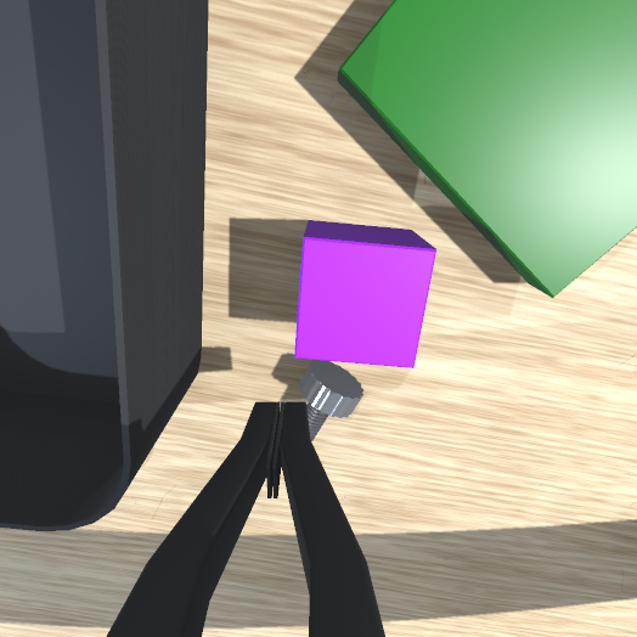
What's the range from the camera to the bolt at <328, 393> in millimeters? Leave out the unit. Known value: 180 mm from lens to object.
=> 180
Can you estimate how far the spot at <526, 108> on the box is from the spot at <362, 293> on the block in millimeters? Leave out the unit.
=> 87
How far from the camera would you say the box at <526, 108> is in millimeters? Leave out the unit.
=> 143
